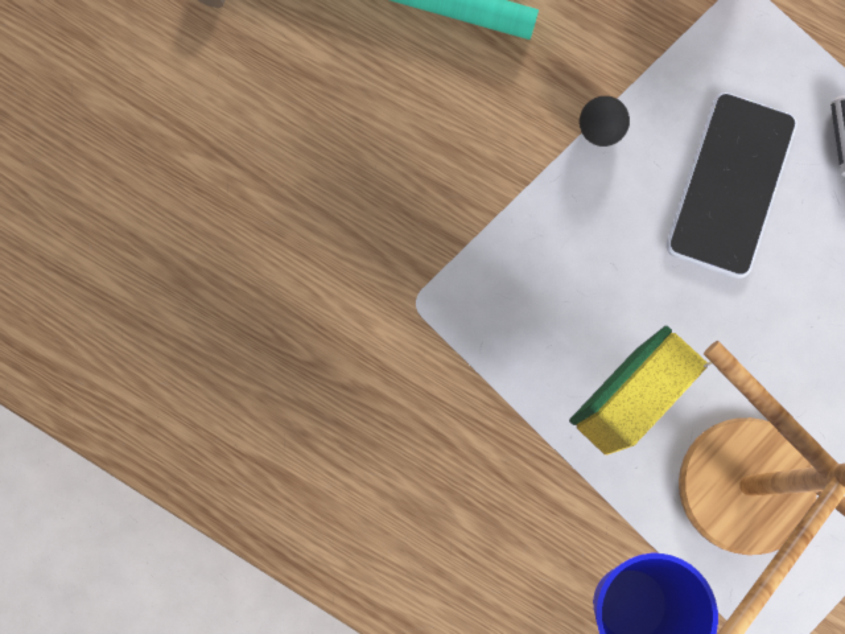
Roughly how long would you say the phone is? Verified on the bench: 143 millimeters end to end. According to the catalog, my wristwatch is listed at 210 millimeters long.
It's 143 millimeters long.
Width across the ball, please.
38 millimeters
